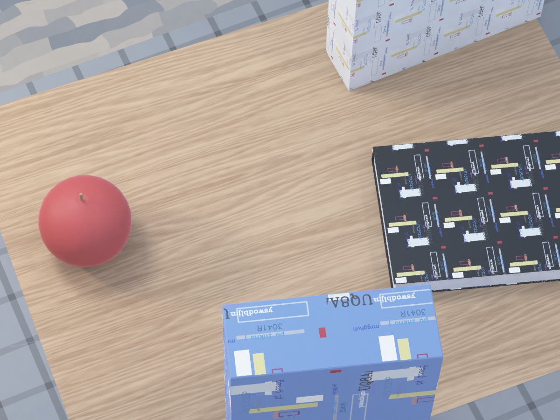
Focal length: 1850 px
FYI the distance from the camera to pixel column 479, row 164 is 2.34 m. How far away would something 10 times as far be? 23.4 m
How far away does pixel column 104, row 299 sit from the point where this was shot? 2.28 m
